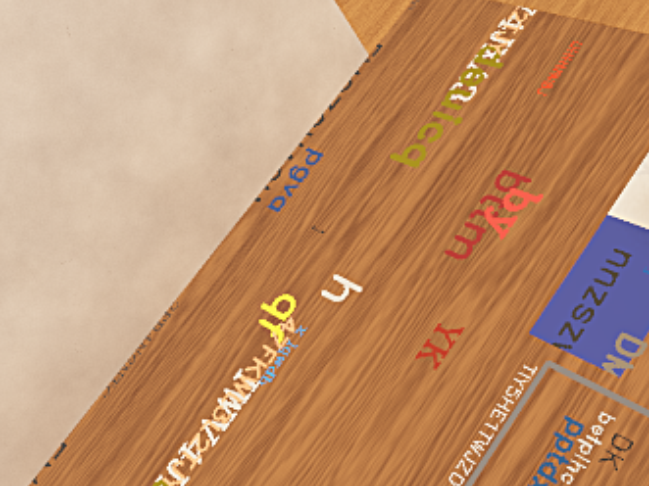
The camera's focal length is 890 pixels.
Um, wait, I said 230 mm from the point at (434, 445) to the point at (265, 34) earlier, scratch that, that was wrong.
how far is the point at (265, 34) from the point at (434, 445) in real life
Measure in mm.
327

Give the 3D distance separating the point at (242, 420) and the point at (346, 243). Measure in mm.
91

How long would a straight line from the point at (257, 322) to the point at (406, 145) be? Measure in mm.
108

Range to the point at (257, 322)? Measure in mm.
408

